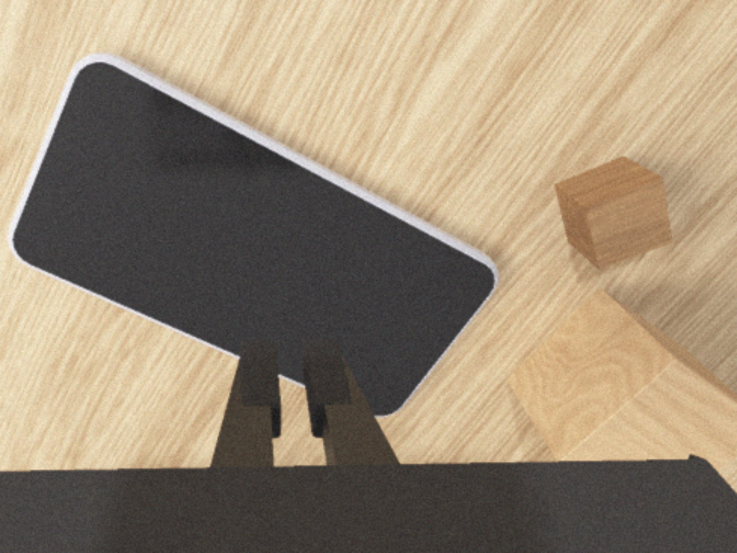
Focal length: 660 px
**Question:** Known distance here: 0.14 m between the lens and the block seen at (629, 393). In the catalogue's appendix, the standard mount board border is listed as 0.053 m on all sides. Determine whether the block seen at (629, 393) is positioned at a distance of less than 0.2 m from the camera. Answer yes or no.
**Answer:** yes

